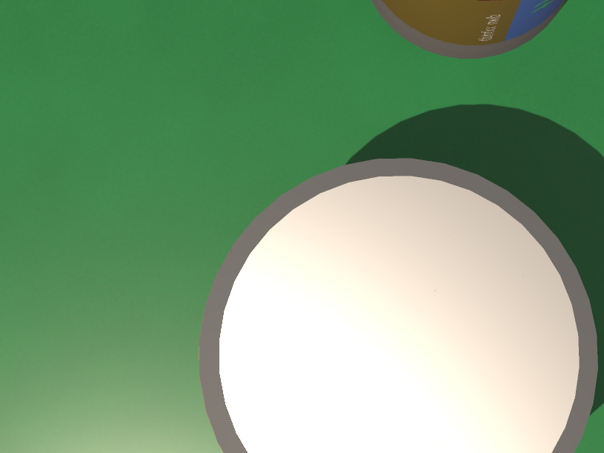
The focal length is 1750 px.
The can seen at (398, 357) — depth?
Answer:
319 mm
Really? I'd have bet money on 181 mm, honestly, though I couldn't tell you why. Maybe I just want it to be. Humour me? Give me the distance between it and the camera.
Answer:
319 mm
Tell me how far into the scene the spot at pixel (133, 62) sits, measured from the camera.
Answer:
440 mm
